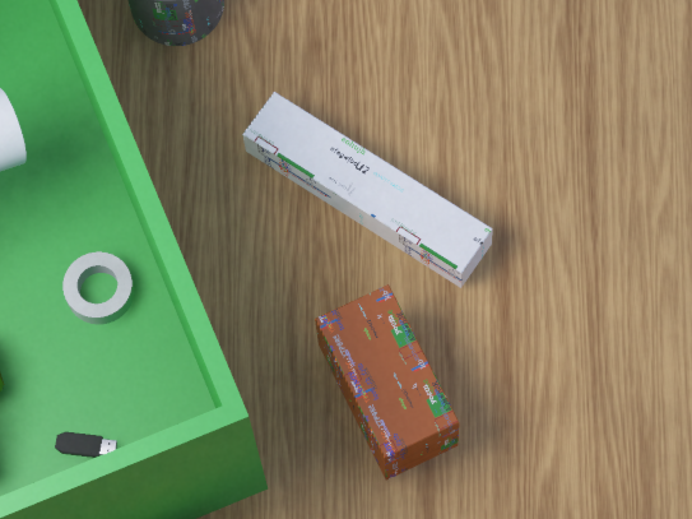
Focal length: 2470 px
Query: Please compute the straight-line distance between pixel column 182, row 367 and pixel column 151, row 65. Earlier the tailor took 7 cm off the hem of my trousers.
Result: About 26 cm
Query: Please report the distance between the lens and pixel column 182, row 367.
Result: About 195 cm
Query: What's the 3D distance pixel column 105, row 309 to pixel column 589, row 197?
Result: About 40 cm
